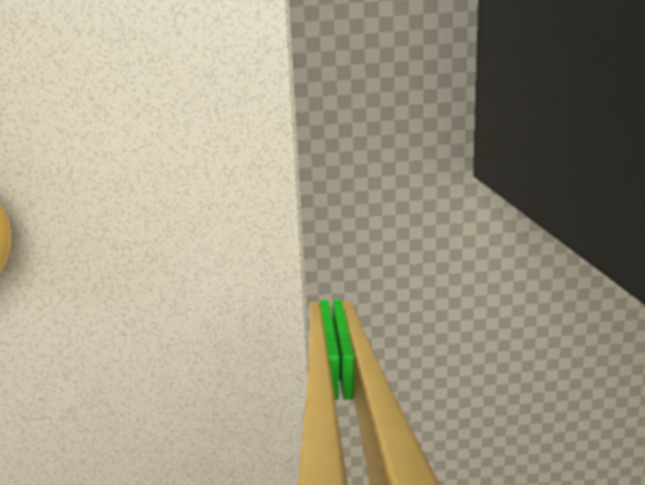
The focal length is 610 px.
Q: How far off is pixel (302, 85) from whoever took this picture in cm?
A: 107.7
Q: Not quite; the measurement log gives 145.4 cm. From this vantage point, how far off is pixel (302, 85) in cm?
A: 145.4
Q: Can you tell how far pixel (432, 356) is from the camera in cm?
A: 173.8
